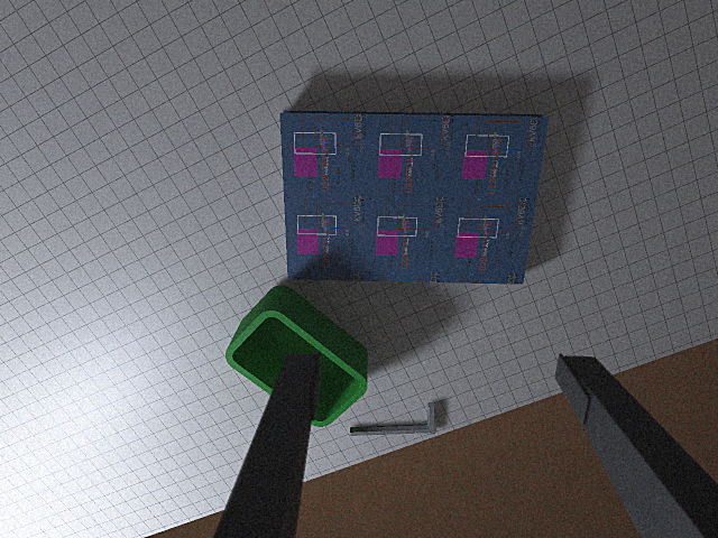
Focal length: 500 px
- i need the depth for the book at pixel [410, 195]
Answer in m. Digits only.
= 0.357
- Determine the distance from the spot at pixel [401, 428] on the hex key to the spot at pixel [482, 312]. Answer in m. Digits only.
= 0.134
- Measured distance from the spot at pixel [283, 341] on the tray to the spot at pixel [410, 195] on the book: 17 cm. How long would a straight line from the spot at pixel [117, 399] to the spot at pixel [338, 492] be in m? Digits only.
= 1.066
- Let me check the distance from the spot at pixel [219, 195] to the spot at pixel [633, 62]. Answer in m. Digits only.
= 0.313
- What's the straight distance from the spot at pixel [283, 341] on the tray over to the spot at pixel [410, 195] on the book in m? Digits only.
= 0.17
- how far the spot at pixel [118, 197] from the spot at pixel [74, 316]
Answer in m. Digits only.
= 0.121
